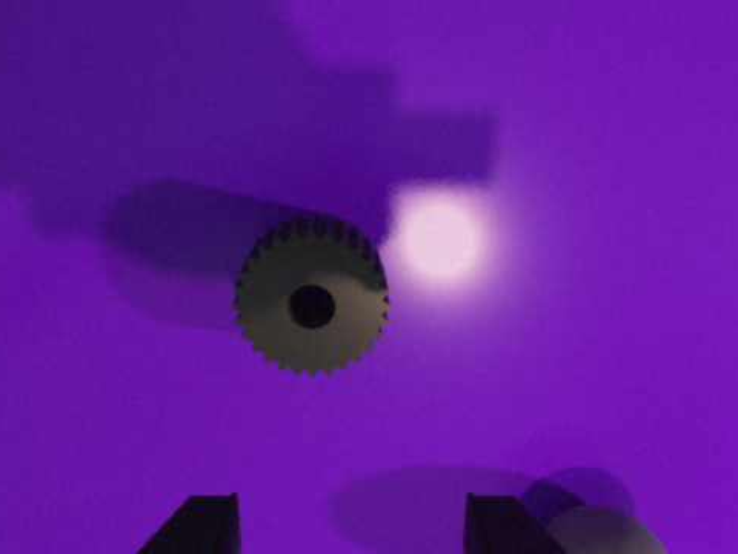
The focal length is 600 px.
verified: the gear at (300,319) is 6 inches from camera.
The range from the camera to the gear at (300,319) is 6 inches.
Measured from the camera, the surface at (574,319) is 7 inches away.
